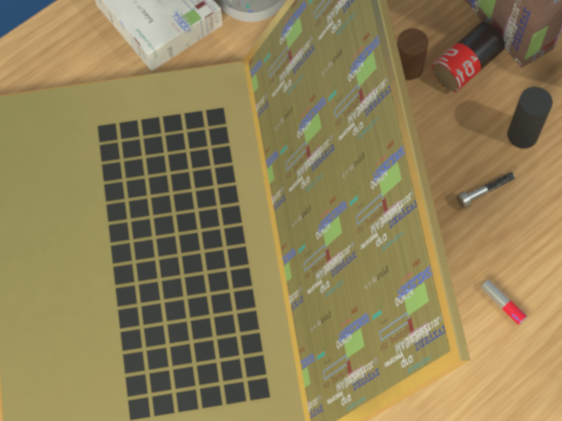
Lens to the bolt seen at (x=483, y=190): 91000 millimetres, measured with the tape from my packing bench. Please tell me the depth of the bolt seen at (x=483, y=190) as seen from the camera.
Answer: I think there's been a mix-up: it looks like 978 millimetres, not 91000 millimetres.
